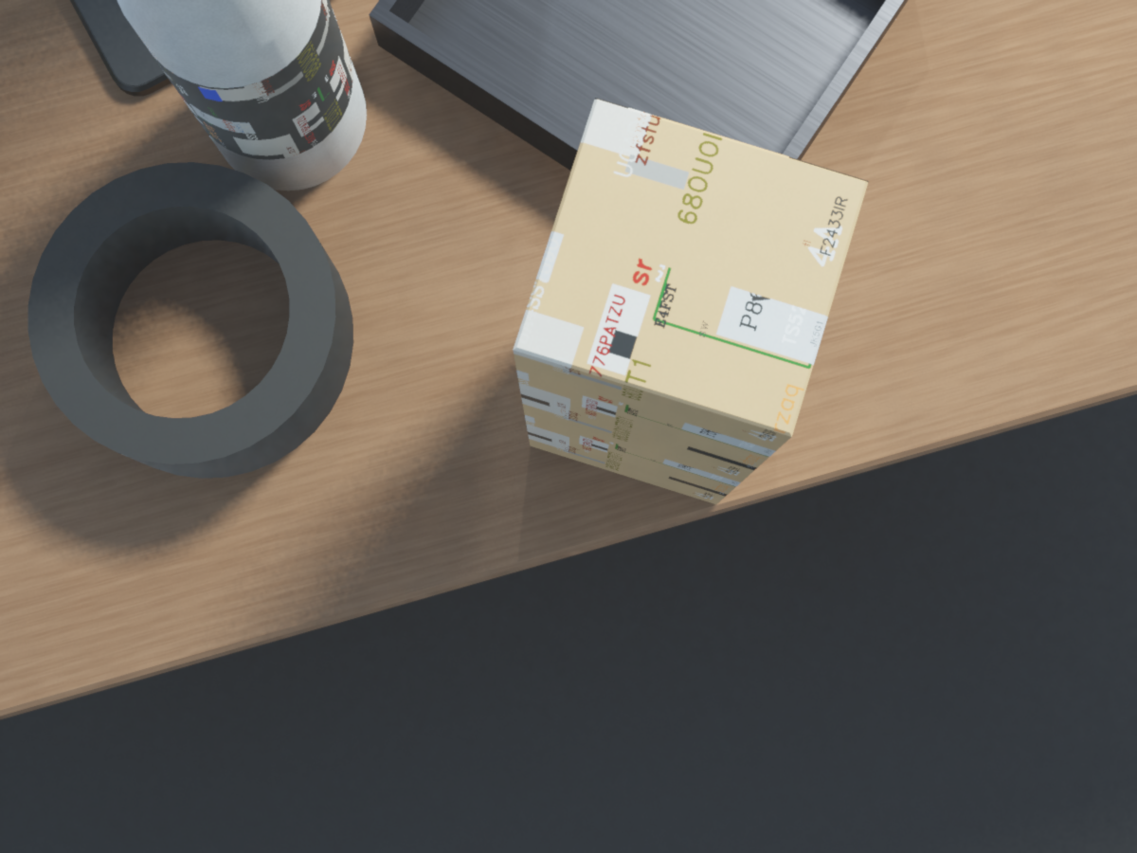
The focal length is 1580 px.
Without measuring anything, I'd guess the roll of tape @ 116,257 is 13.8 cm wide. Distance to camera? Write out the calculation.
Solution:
Physical size ≈ 10.8 cm
Edges: (57, 405), (320, 243)
Size in pixels = √((320 − 57)² + (405 − 243)²) = 309 px
Depth = focal length × physical size / size in pixels = 1580 × 10.8 / 309 = 55.2 cm
